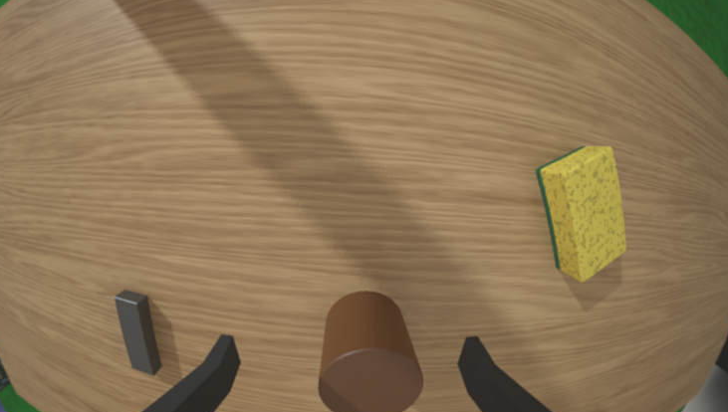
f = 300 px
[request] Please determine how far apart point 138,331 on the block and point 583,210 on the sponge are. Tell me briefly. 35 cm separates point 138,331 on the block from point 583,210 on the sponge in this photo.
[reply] 35 cm
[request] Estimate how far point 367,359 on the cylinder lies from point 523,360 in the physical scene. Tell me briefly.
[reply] It comes to 18.4 cm.
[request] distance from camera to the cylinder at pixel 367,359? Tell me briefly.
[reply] 13.8 cm from the camera.
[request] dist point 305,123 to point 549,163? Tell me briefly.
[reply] Straight line: 17.8 cm.
